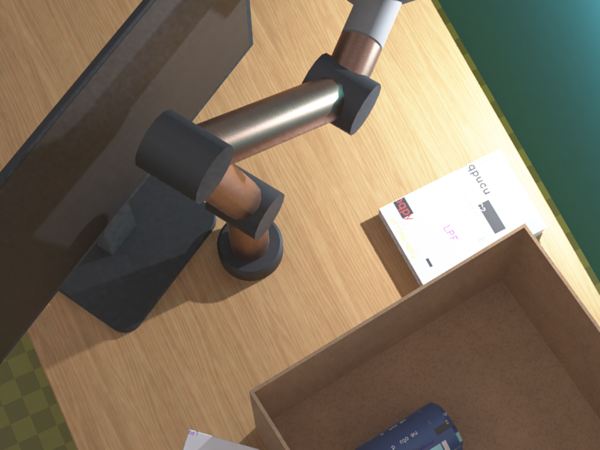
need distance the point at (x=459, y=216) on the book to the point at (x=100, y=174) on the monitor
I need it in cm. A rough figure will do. around 53 centimetres
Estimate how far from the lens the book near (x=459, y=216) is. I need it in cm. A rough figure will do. around 193 centimetres
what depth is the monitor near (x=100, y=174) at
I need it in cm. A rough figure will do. around 168 centimetres
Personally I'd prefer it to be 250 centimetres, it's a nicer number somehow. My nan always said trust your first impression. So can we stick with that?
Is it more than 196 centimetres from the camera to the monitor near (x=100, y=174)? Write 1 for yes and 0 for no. 0
